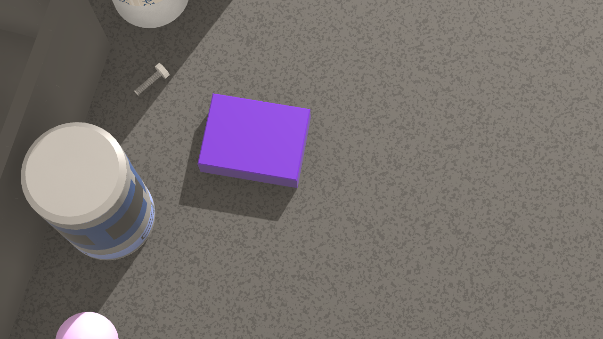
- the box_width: 7.3 centimeters
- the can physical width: 6.3 centimeters
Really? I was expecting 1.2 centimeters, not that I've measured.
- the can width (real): 6.3 centimeters
